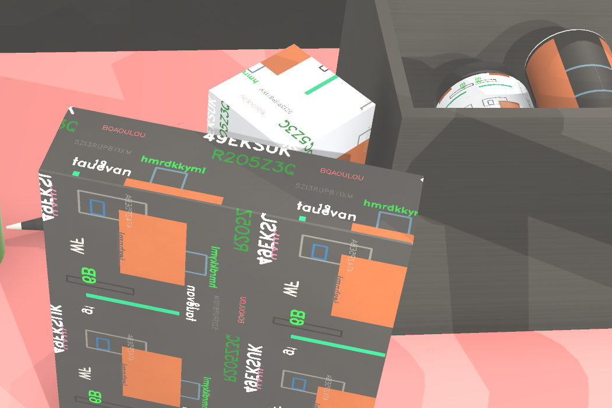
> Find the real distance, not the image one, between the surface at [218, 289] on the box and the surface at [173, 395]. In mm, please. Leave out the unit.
114
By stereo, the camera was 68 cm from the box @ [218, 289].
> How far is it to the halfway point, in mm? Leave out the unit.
340
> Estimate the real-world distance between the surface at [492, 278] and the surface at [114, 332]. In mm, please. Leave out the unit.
287
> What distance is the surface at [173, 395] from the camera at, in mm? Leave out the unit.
762
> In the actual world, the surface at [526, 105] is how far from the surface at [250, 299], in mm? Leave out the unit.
316
